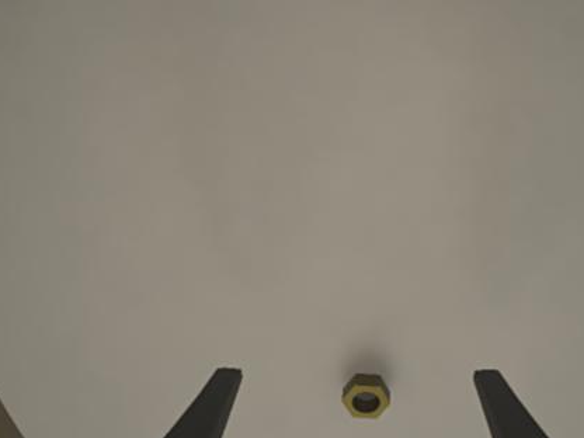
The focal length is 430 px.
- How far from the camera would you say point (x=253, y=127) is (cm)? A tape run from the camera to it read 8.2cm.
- 8.2cm
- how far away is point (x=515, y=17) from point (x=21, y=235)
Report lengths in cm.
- ~12.7cm
